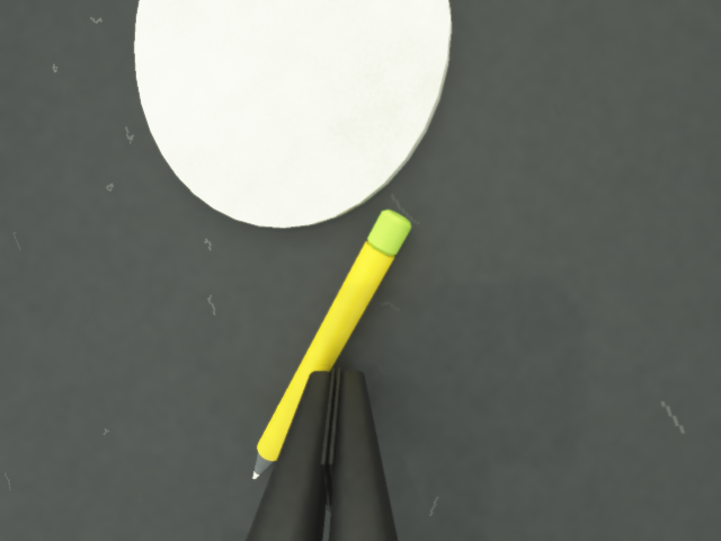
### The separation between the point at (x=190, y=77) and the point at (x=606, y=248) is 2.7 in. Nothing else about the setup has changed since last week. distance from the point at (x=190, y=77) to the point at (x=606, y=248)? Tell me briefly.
Measured in 3D, the distance from the point at (x=190, y=77) to the point at (x=606, y=248) is 2.7 in.

